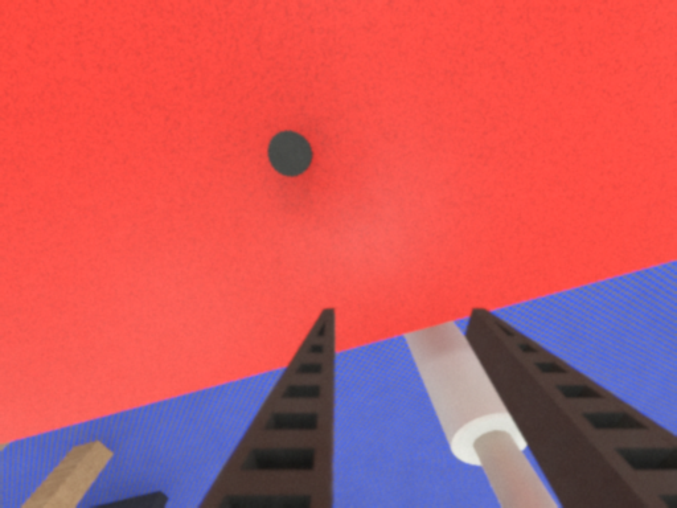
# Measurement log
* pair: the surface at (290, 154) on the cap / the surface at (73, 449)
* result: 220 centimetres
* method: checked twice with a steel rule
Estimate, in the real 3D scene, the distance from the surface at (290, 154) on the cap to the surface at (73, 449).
220 centimetres
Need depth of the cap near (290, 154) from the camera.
The camera is 15.1 centimetres from the cap near (290, 154).
